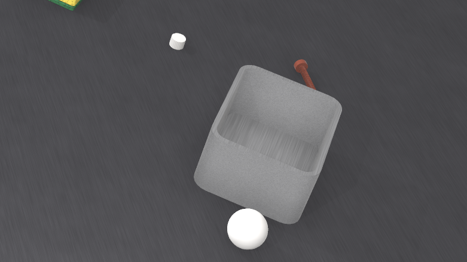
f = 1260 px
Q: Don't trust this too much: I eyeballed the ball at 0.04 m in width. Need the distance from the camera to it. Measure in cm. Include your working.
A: Physical size ≈ 3.9 cm
Edge pixels: (227, 228), (267, 228)
Size in the image = 267 - 227 = 40 px
Depth = focal length * physical size / size in the image = 1260 * 3.9 / 40 = 122.8 cm
